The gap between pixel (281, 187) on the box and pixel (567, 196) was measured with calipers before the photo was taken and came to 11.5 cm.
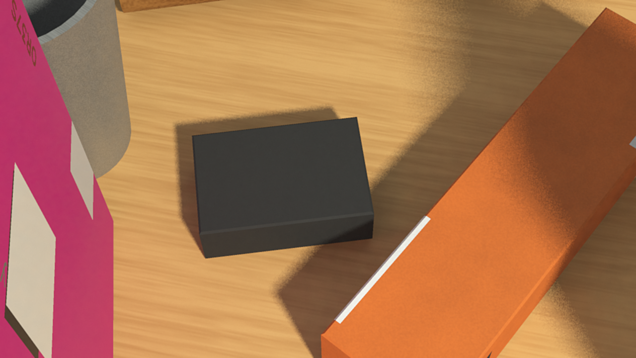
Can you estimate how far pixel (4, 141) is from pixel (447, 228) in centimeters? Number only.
17.7

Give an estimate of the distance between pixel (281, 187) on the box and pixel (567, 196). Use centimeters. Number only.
11.5

